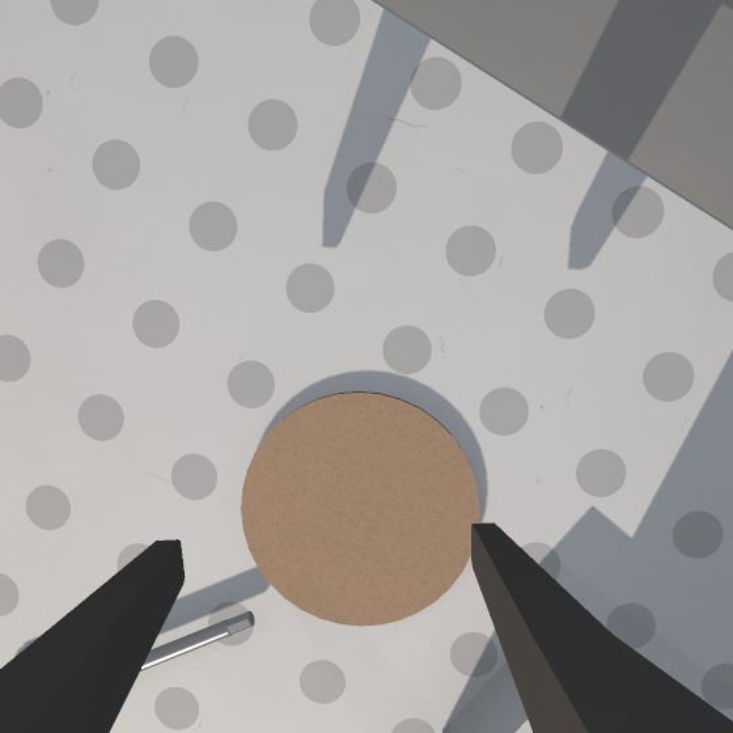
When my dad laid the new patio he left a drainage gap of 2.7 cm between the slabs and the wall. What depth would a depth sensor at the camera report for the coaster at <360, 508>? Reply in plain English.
20.1 cm, roughly.
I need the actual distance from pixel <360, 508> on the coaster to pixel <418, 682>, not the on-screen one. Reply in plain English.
7.9 cm
